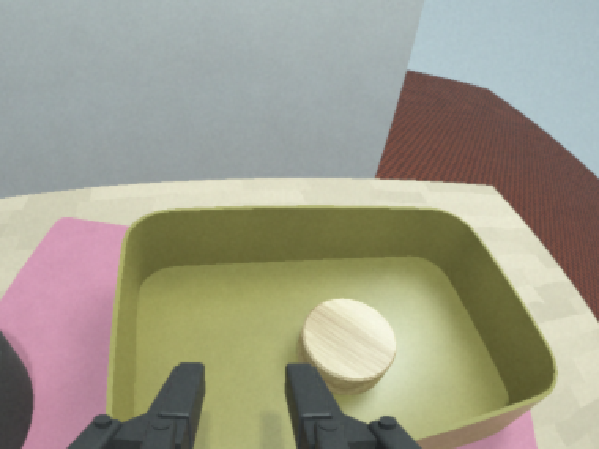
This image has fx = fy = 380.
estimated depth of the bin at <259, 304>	257 mm.
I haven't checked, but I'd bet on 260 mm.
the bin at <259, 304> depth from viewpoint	257 mm.
